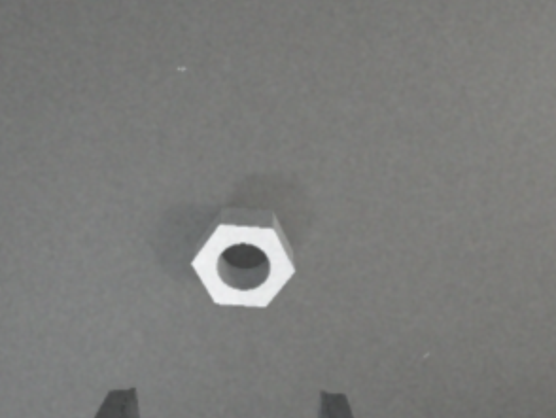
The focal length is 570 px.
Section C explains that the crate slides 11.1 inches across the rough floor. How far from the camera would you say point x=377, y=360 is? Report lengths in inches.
It's 11.6 inches away.

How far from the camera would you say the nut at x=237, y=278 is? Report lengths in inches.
Somewhere near 10.3 inches.

